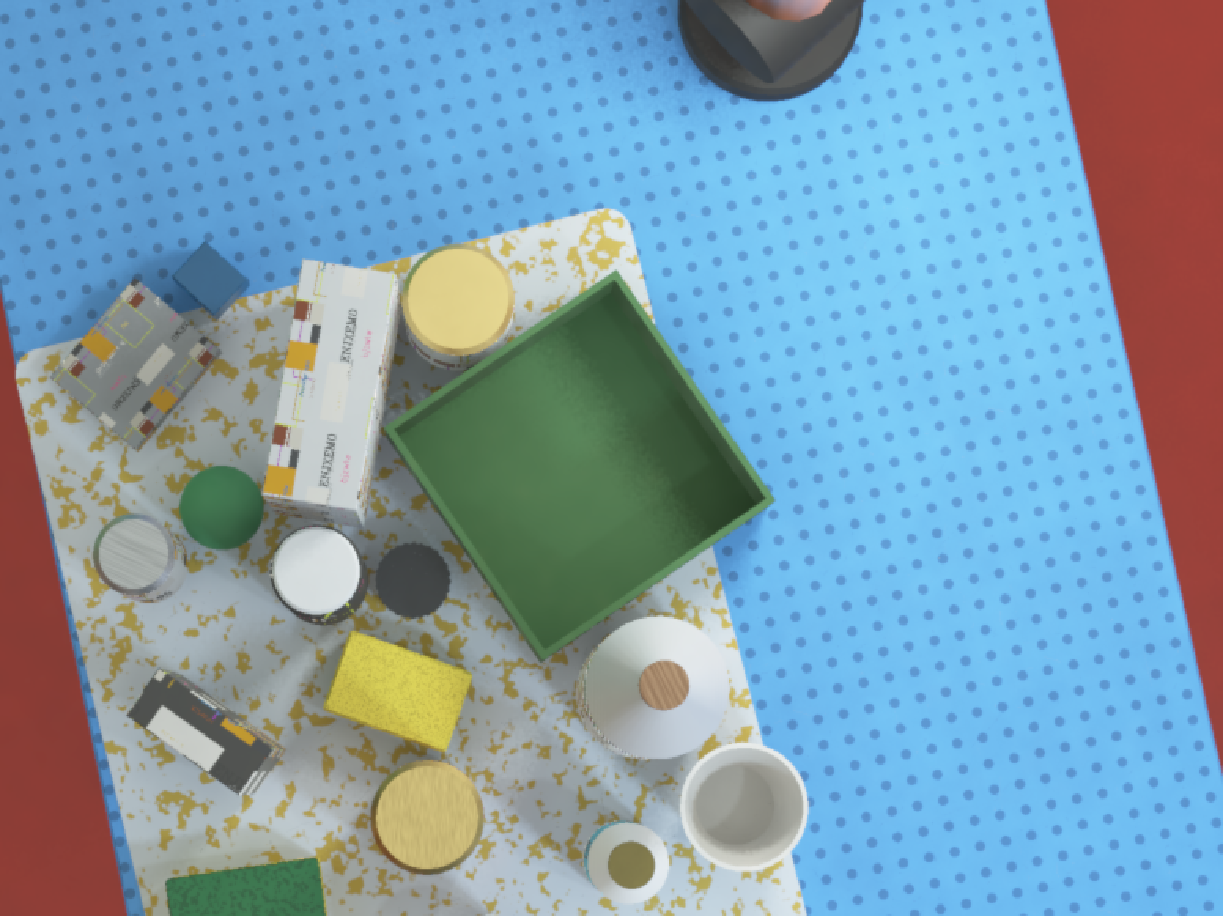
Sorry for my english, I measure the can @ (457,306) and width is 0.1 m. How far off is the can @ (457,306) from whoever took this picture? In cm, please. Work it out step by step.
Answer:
Physical size = 10.0 cm (your figure)
Endpoints: (403, 307), (513, 307)
Apparent size = 513 - 403 = 110 px
Focal length: about 3950 px
Distance from the camera = focal length * physical size / apparent size = 3950 * 10.0 / 110 = 359.1 cm
